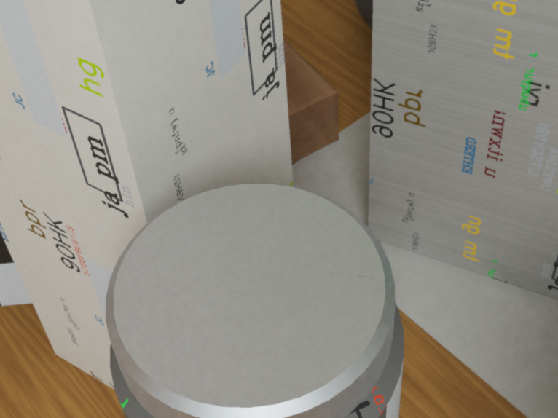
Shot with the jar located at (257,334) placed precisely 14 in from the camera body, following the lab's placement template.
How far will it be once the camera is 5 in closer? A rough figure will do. 9 in
